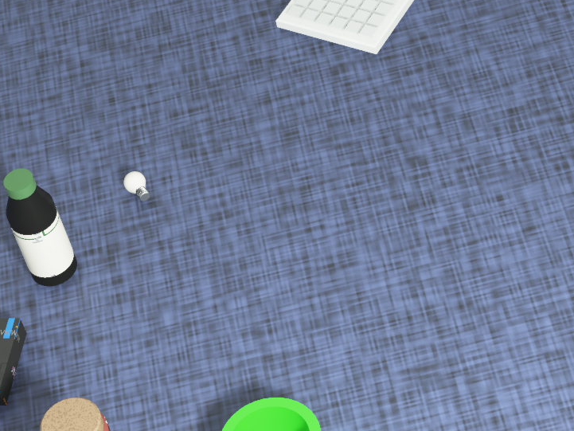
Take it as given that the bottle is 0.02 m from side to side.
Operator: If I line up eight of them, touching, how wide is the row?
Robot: 0.16 m.
